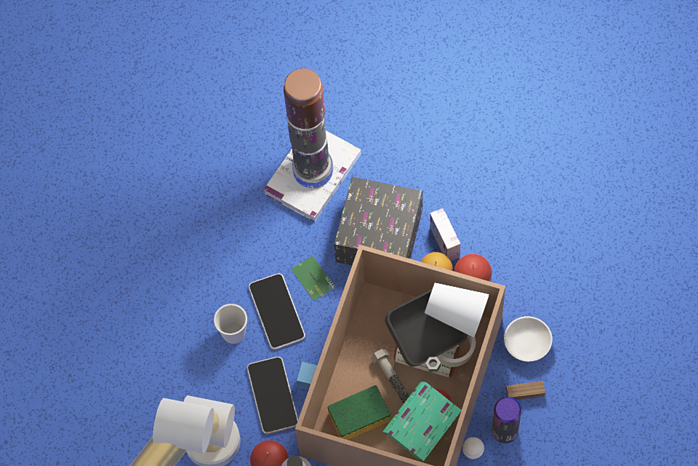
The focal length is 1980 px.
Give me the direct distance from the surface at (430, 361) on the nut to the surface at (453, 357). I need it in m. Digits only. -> 0.08
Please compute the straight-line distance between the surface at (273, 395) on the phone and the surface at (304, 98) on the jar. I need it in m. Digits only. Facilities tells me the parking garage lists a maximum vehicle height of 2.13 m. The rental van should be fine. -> 0.61
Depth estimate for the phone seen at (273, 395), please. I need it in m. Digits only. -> 3.98
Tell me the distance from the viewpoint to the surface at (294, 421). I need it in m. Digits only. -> 3.95
